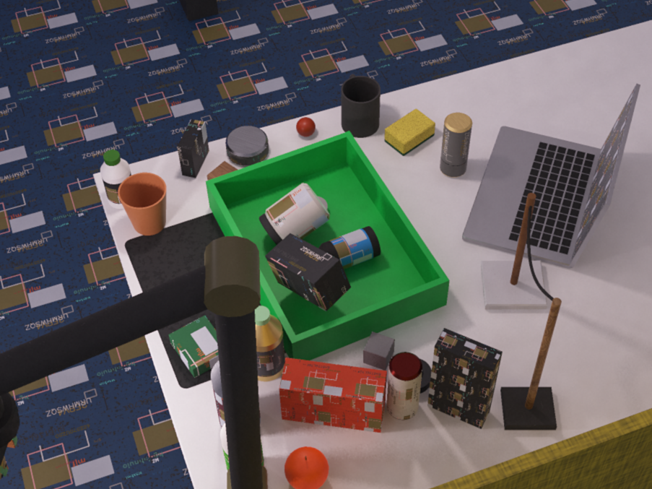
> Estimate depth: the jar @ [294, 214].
1.9 m.
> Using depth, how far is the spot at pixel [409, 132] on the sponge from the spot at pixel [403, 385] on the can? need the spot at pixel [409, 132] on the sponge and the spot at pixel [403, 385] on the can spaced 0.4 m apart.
0.6 m.
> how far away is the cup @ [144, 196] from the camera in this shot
2 m.
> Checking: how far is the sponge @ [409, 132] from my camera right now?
2.1 m.
